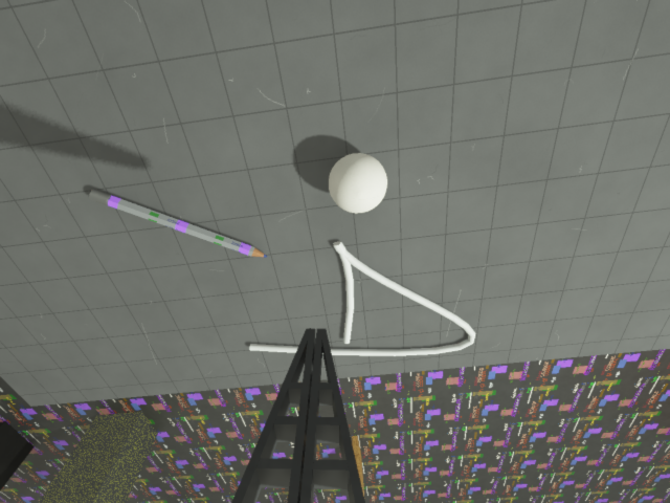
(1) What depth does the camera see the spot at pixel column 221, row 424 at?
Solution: 177.7 cm.
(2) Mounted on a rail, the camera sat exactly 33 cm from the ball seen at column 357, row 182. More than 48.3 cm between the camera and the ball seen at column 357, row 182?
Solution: No.
